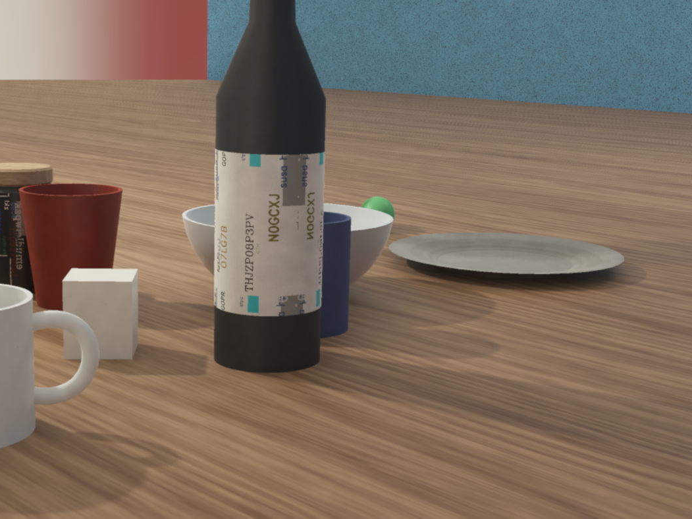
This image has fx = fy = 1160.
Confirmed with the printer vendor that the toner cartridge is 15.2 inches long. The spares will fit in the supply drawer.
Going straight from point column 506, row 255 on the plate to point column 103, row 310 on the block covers 22.1 inches.
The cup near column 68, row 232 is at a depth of 37.2 inches.
